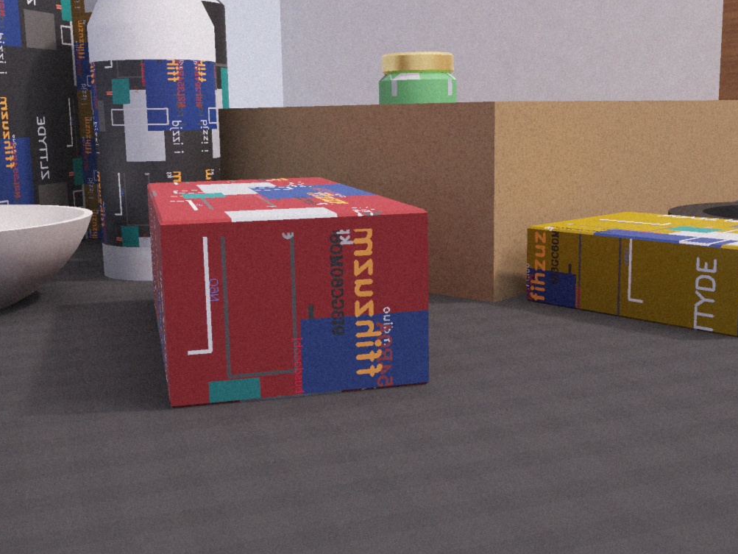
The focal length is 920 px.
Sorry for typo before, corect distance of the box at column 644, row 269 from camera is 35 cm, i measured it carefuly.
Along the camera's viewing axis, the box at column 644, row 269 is 35 cm out.
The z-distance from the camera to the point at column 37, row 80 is 56.5 cm.
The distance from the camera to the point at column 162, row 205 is 29.4 cm.
